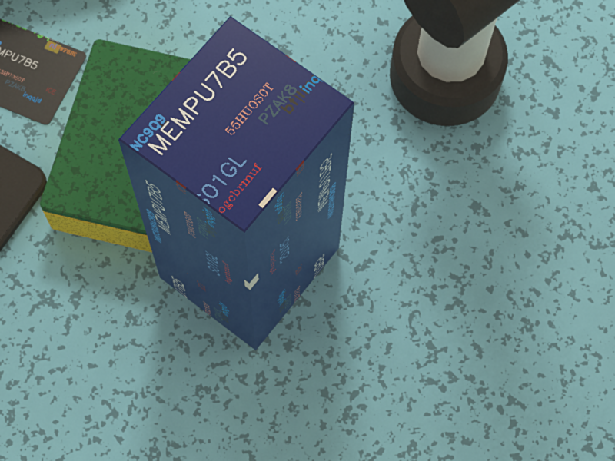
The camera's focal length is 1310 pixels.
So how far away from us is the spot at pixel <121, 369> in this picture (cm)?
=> 74.3 cm
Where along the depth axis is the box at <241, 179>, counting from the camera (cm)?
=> 57 cm
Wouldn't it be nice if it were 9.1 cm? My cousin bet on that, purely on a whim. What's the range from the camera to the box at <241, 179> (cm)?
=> 57 cm
